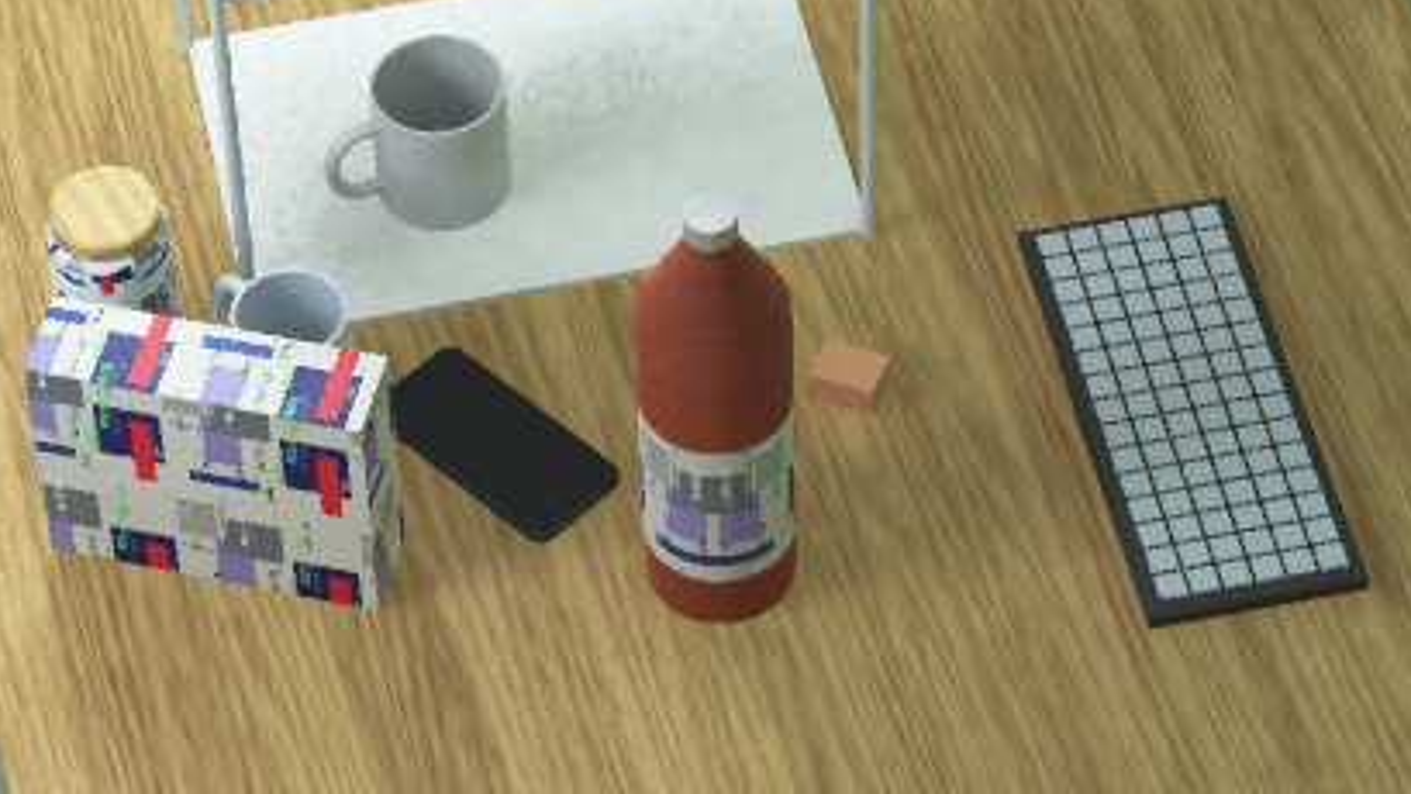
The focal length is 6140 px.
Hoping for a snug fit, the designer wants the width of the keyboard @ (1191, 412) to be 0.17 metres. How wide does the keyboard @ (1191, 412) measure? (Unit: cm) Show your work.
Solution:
Depth ≈ 361.8 cm
Opposite edges: (1086, 447), (1292, 377)
Size in pixels = √((1292 - 1086)² + (447 - 377)²) = 218 px
Physical size = depth · size in pixels / focal length = 361.8 · 218 / 6140 = 12.8 cm
